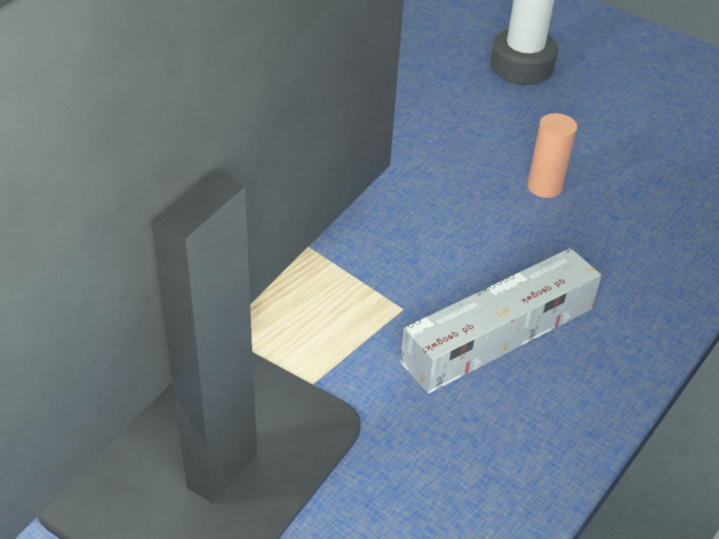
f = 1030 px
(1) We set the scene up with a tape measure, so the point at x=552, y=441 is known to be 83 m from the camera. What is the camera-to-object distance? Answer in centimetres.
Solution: I think there's been a mix-up: it looks like 83.2 centimetres, not 83 m.
